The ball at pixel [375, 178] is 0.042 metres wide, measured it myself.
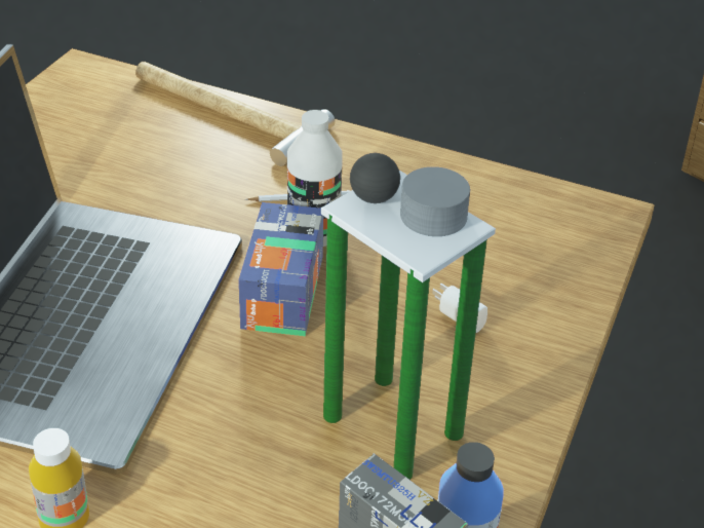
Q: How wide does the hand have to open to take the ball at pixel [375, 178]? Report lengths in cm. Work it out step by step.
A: Real size ~ 4.2 cm (from the question)
So the width is 4.2 cm.
